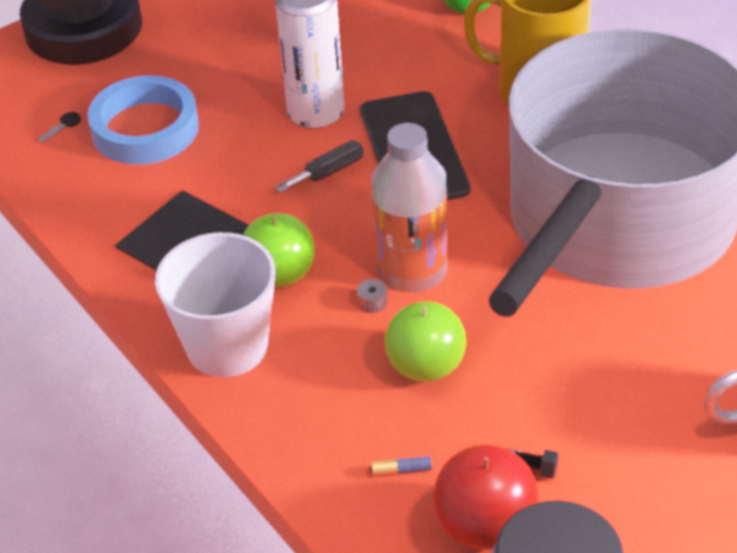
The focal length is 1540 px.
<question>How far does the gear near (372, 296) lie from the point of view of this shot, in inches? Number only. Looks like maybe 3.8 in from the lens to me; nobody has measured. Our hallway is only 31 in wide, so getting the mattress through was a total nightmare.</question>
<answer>49.1</answer>
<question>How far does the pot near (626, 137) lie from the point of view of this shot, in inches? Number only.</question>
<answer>54.6</answer>
